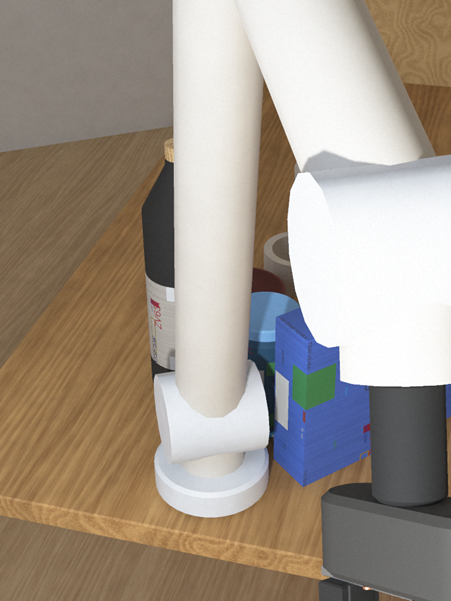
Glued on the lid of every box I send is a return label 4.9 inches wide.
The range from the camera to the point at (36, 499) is 44 inches.
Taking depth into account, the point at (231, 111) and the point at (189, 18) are 3 inches apart.
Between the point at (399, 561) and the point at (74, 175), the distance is 127 inches.
